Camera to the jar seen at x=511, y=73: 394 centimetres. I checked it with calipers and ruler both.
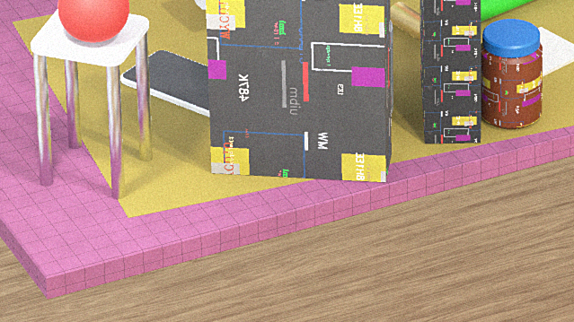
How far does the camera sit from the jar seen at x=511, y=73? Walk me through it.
Distance from the camera ≈ 394.0 cm (your figure)
Answer: 394.0 cm
